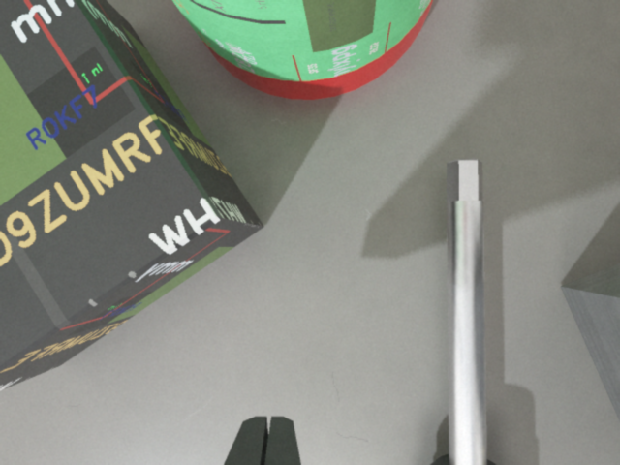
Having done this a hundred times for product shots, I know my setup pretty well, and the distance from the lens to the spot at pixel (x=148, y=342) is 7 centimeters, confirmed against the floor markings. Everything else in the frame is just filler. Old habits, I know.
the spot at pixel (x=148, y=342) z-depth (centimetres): 7
